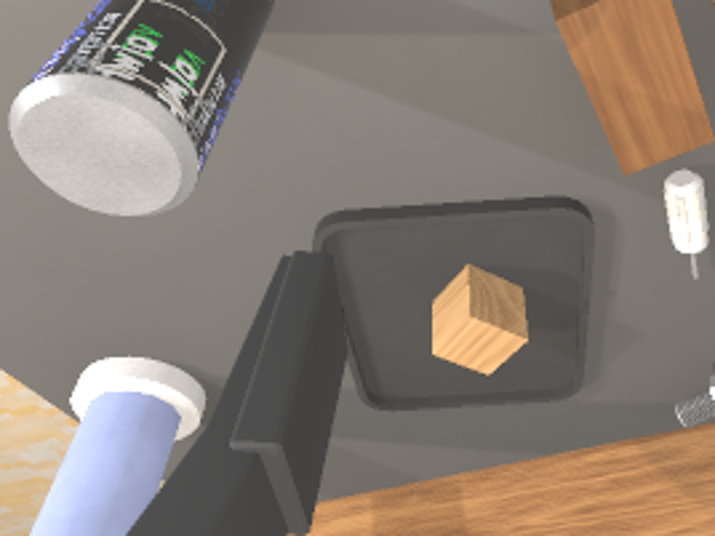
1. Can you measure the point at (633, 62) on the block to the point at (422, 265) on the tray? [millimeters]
187 mm
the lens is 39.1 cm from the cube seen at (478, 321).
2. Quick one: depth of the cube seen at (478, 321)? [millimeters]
391 mm
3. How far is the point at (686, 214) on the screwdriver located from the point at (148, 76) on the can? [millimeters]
282 mm
